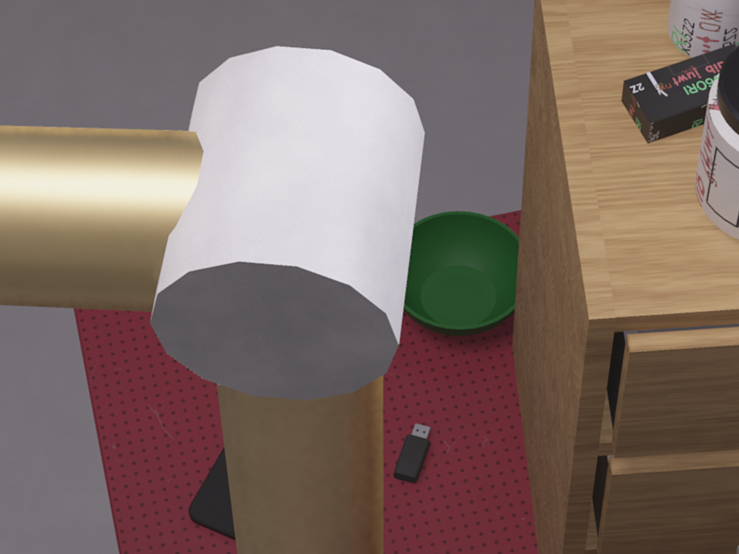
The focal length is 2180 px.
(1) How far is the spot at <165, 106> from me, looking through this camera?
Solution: 269.7 cm or so.
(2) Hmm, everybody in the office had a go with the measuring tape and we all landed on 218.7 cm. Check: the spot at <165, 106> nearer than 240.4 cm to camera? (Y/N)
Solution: Y
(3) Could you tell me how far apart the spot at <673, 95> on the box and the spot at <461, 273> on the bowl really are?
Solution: 39.9 cm
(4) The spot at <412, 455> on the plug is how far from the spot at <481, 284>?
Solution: Straight line: 13.7 cm.
